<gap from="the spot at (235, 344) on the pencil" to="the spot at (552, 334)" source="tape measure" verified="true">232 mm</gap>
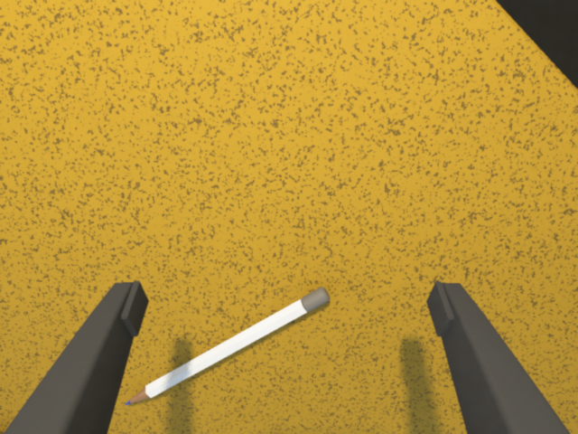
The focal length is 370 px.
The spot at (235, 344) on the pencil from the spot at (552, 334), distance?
232 mm

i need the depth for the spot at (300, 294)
The camera is 261 mm from the spot at (300, 294).

